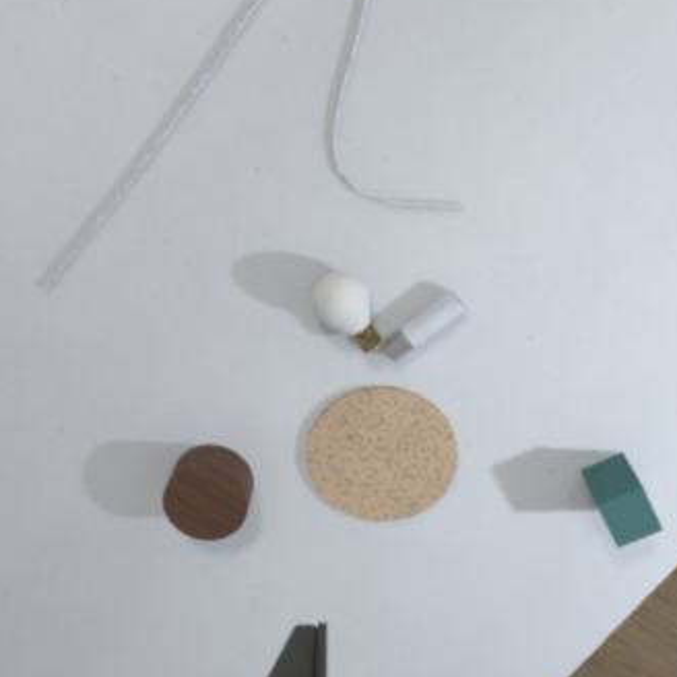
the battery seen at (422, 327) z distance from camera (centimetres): 46.5
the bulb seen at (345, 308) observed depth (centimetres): 44.4
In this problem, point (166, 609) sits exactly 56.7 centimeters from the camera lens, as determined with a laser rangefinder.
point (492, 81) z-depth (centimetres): 43.6
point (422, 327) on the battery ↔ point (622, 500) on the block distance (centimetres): 15.1
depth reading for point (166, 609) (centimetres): 56.7
